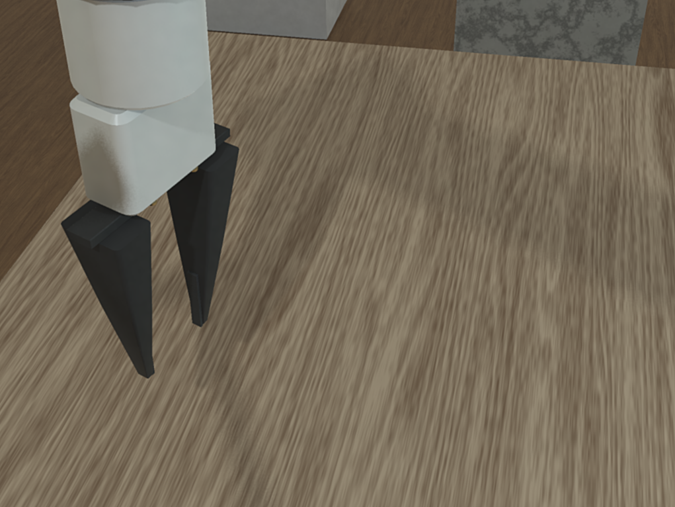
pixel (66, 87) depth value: 259 centimeters.
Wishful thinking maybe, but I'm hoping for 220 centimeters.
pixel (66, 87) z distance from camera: 259 centimeters.
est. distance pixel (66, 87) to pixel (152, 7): 229 centimeters.
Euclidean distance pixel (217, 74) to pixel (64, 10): 67 centimeters.
